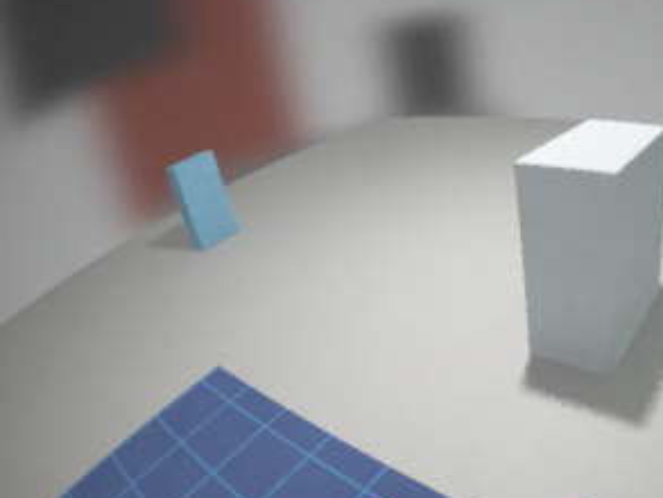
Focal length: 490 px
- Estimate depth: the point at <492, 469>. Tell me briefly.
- Somewhere near 111.8 cm.
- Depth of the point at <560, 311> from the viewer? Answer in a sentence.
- The depth is 130.5 cm.
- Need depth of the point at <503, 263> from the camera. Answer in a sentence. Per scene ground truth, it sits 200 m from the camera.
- About 205 cm, going by the photo. Is 200 m a typo?
